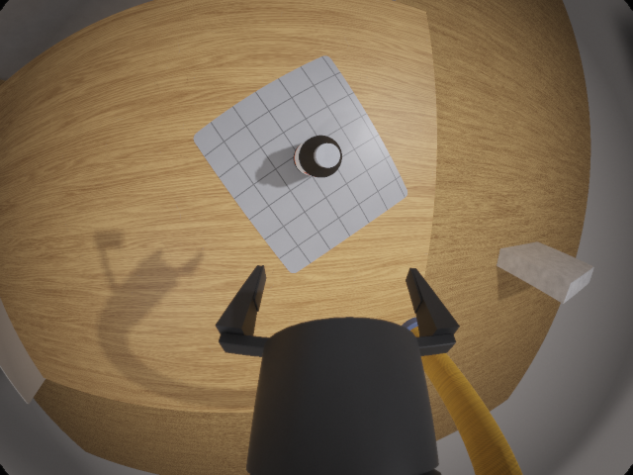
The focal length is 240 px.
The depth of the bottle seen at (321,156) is 277 mm.
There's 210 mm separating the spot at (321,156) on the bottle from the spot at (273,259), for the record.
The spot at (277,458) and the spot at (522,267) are 2026 mm apart.
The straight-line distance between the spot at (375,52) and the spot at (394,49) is 42 mm.
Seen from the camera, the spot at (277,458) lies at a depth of 41 mm.
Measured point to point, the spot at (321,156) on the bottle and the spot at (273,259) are 210 mm apart.
